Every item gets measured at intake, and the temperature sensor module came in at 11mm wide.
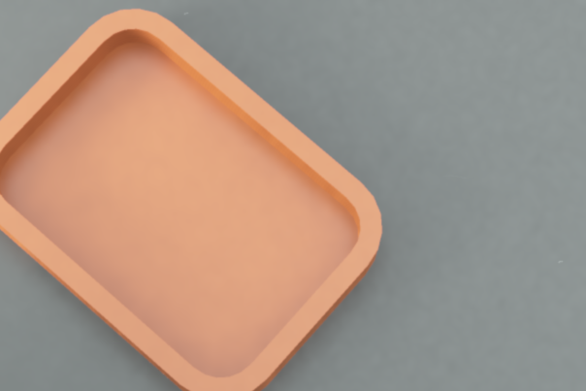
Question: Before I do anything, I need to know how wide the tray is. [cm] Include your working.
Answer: Depth ≈ 55.7 cm
Endpoints: (39, 80), (318, 327)
Apparent size = sqrt((318 - 39)^2 + (327 - 80)^2) = 373 px
Focal length ≈ 1710 px
Physical size = depth * apparent size / focal length = 55.7 * 373 / 1710 = 12.1 cm
